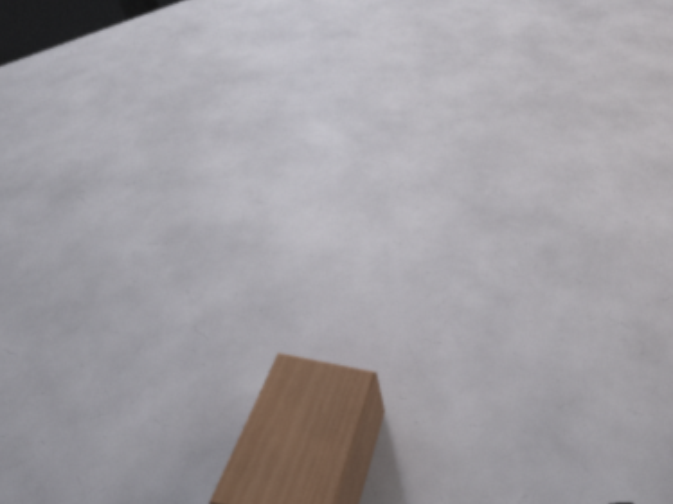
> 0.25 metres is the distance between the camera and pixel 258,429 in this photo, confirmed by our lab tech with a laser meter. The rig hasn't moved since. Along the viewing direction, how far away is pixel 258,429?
0.25 metres
